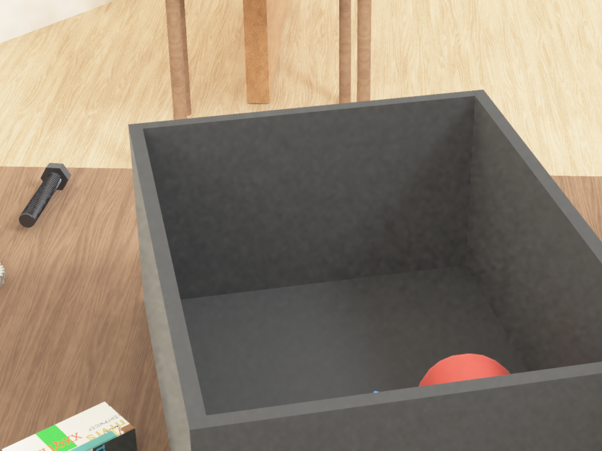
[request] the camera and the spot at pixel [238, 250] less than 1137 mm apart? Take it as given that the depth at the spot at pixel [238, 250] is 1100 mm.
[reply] Yes.
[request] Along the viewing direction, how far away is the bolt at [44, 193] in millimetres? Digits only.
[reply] 1247
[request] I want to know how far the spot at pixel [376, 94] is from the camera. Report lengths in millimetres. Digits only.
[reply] 3111
